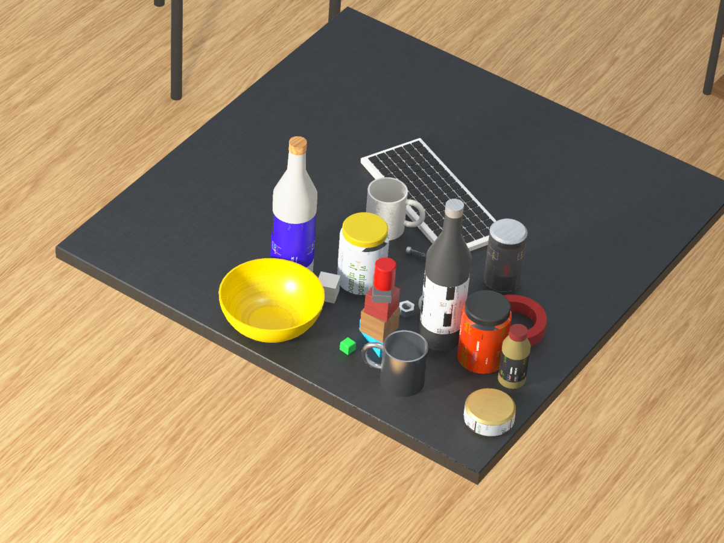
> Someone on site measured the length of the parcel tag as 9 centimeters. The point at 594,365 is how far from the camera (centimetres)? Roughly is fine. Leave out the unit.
536
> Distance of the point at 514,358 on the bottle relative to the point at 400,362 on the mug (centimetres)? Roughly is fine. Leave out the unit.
19
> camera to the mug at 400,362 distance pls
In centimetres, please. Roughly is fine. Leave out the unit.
406
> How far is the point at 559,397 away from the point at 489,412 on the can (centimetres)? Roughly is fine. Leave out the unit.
125
